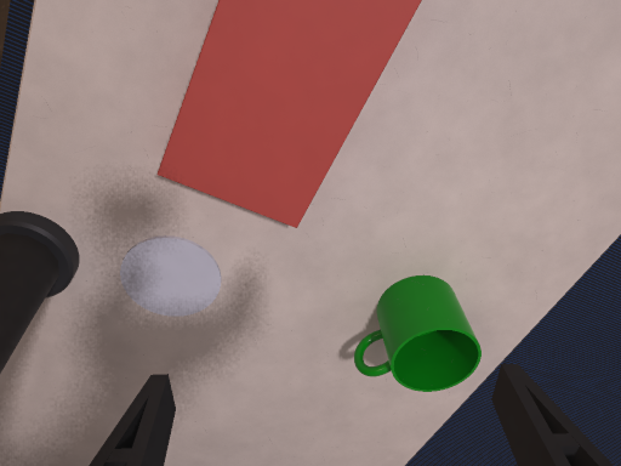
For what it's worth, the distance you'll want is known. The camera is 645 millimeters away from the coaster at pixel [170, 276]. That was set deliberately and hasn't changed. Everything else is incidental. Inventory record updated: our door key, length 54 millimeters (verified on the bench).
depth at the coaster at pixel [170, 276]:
645 millimeters.
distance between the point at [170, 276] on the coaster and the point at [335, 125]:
304 millimeters.
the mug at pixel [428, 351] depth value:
703 millimeters.
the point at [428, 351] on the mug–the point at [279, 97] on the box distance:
425 millimeters.
